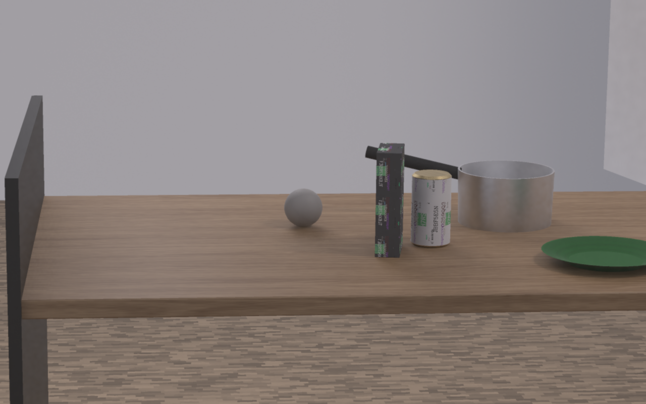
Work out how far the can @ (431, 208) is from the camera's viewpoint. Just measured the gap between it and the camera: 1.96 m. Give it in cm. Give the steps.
Distance ≈ 196.0 cm (as stated)
So the depth is 196.0 cm.
